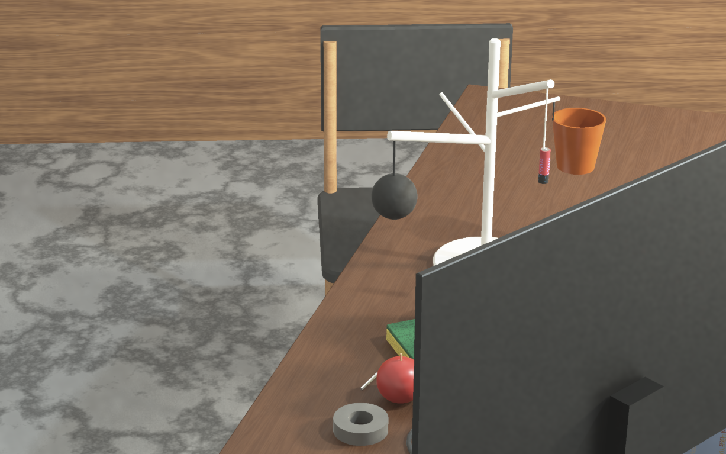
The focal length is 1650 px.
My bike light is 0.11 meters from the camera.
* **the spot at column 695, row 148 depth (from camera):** 2.91 meters.
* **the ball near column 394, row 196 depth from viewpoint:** 2.35 meters.
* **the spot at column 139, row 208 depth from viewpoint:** 4.71 meters.
